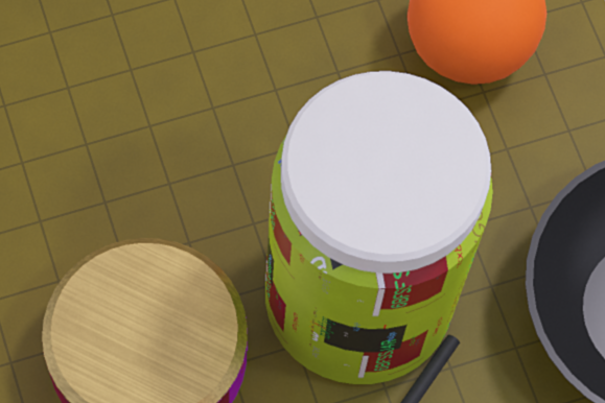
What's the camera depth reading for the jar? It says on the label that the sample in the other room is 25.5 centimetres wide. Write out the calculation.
Physical size ~ 7.7 cm
Edge pixels: (270, 222), (481, 234)
Size in the image = sqrt((481 - 270)**2 + (234 - 222)**2) = 211 px
Focal length ~ 1700 px
Distance from the camera = focal length * physical size / size in the image = 1700 * 7.7 / 211 = 62.0 cm
